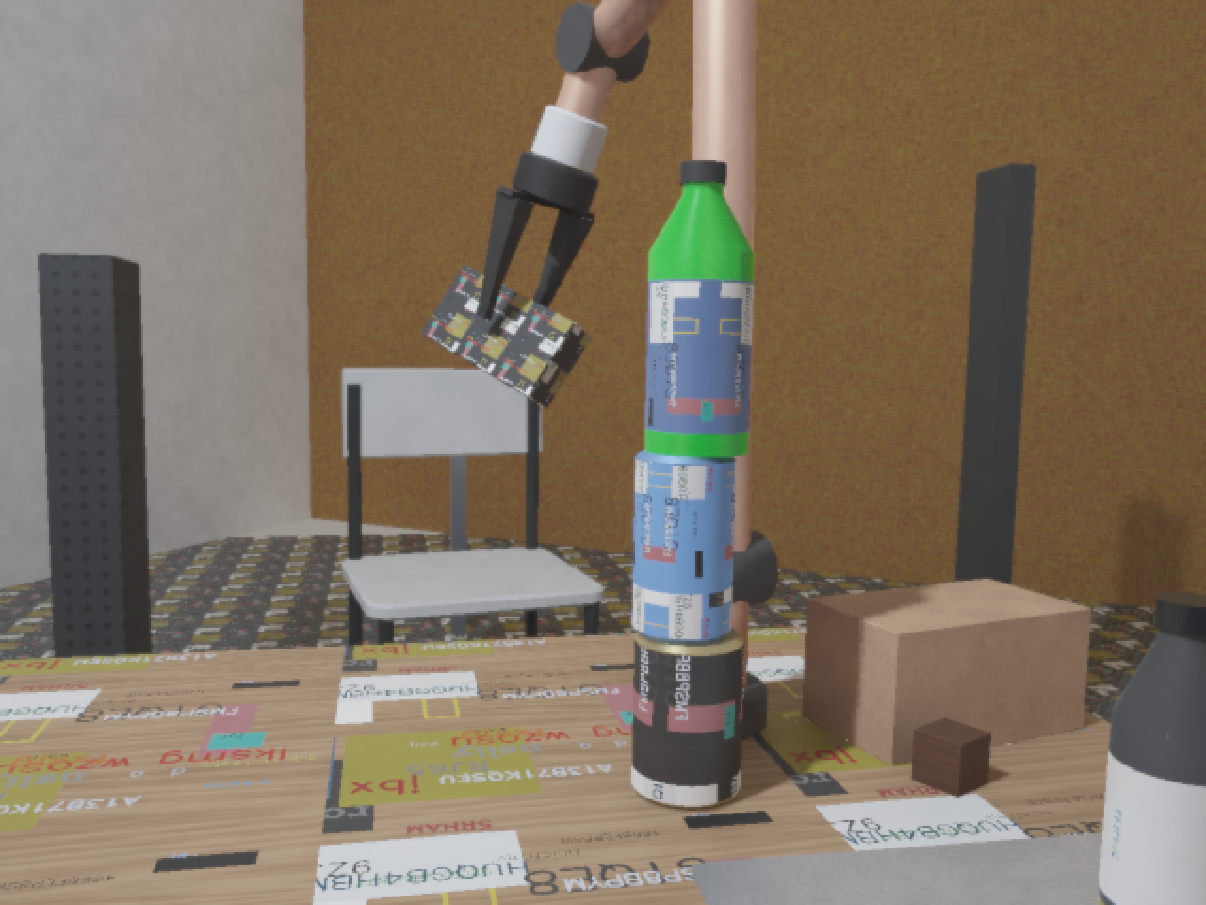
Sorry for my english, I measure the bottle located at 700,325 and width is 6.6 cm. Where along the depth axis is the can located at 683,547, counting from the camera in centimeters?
approx. 67.1 cm
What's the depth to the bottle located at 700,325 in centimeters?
approx. 65.8 cm
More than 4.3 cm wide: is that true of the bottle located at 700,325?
yes
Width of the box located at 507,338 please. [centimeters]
approx. 8.4 cm
